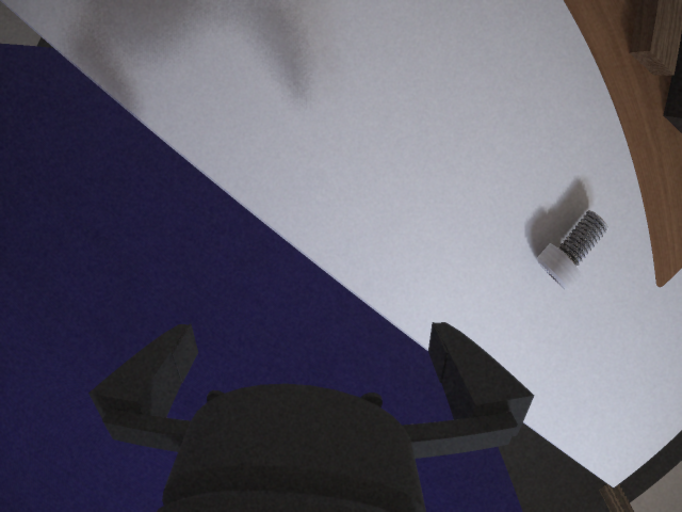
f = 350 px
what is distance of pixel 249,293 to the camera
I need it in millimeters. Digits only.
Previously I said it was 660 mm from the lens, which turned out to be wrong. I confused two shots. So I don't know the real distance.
482
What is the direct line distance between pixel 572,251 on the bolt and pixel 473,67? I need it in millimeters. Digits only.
129
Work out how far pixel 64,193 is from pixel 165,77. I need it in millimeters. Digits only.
279
